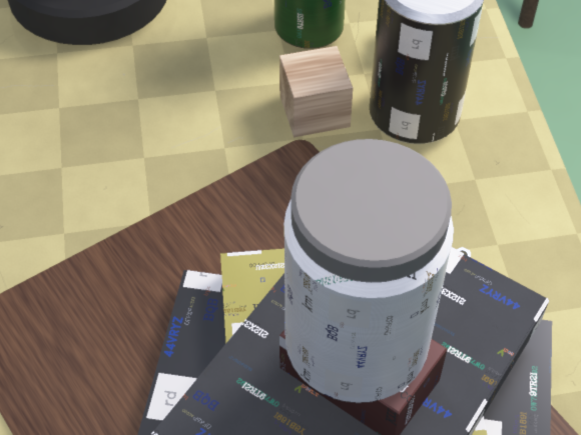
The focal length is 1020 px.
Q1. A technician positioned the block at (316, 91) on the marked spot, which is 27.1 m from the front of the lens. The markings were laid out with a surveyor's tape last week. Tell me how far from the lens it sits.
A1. About 27.1 inches, going by the photo. Is 27.1 m a typo?

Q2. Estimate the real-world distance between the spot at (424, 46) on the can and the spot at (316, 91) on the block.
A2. About 3.5 inches, straight-line.

